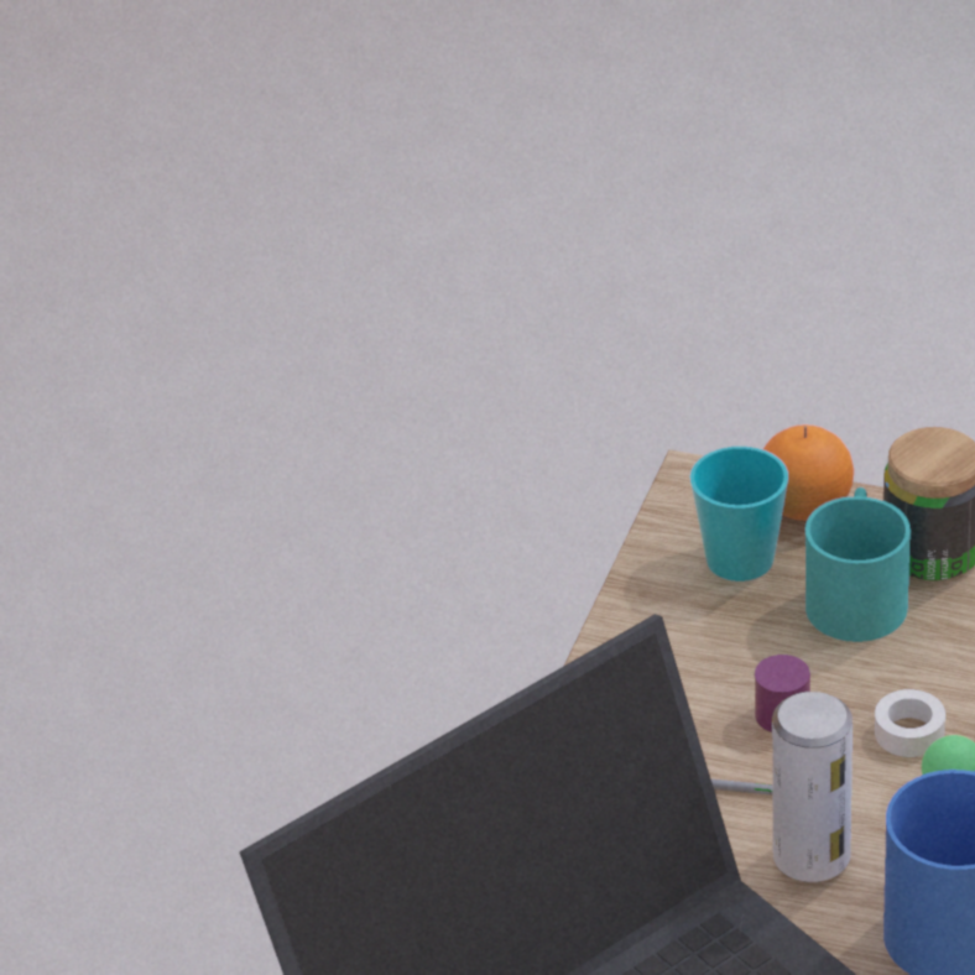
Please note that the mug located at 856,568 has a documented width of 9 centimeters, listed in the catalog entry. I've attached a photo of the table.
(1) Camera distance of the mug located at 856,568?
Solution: 309 centimeters.
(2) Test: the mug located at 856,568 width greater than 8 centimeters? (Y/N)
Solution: Y
